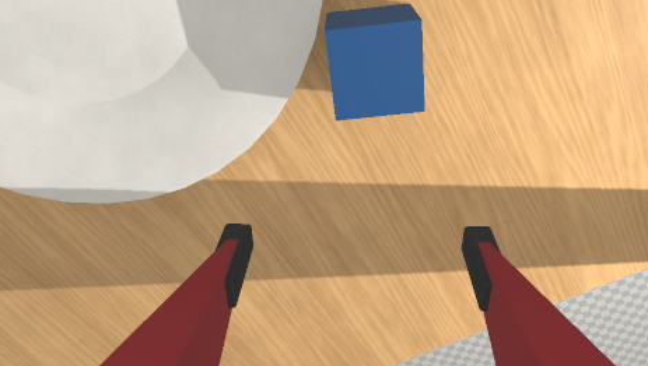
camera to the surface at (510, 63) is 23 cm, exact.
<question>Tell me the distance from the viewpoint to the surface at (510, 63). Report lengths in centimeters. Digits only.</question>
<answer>23</answer>
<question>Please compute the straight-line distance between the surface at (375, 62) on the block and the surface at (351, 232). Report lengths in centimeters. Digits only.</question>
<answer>11.4</answer>
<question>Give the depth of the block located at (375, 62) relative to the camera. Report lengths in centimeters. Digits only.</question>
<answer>19.5</answer>
